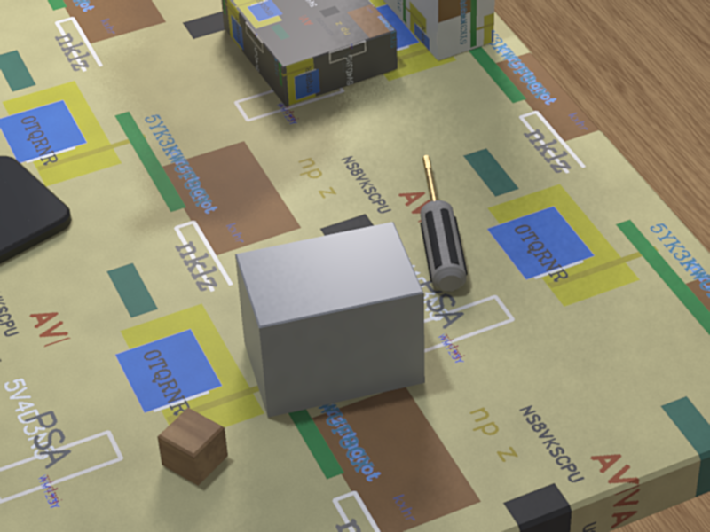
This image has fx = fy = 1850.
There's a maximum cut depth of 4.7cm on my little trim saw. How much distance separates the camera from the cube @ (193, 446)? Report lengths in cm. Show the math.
Real size: about 3.0 cm
Edge pixels: (169, 469), (215, 423)
Size in pixels = sqrt((215 - 169)^2 + (469 - 423)^2) = 65 px
Depth = focal length * real size / size in pixels = 1850 * 3.0 / 65 = 85.4 cm
